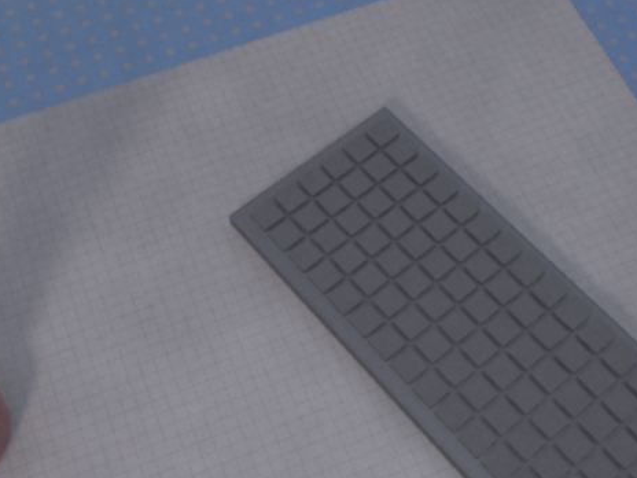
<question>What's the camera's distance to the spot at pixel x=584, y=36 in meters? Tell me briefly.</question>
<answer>Somewhere near 0.759 meters.</answer>
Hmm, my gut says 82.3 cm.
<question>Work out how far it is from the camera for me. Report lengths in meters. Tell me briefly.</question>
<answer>0.759 meters from the camera.</answer>
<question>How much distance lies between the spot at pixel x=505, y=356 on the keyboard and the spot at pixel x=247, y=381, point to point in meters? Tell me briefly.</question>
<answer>Around 0.152 meters.</answer>
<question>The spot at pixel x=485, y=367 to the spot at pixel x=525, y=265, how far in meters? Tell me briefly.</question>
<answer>Around 0.07 meters.</answer>
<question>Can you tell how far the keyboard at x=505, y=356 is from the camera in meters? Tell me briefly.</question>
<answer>About 0.625 meters from the camera.</answer>
